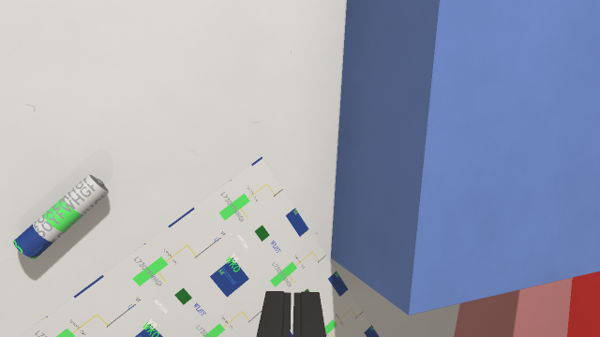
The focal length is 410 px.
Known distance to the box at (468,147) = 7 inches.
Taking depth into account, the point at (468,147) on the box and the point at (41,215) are 7 inches apart.
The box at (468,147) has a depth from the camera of 7 inches.
